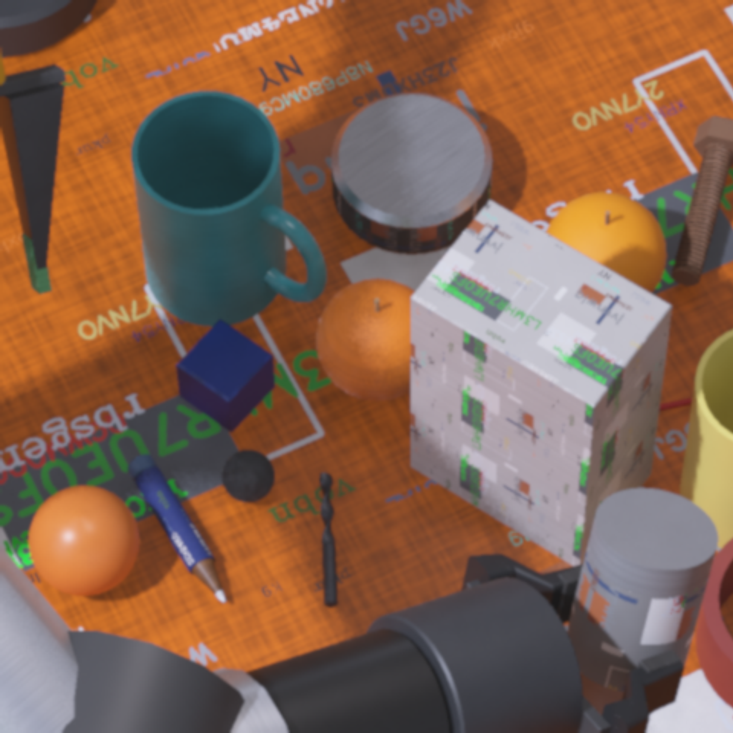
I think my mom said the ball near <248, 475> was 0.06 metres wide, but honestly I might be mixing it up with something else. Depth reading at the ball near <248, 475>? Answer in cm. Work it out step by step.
Real size ≈ 2.6 cm
Opposite edges: (222, 475), (274, 475)
Apparent size = 274 − 222 = 52 px
Focal length ≈ 3500 px
Distance from the camera = focal length × real size ÷ apparent size = 3500 × 2.6 ÷ 52 = 175.0 cm
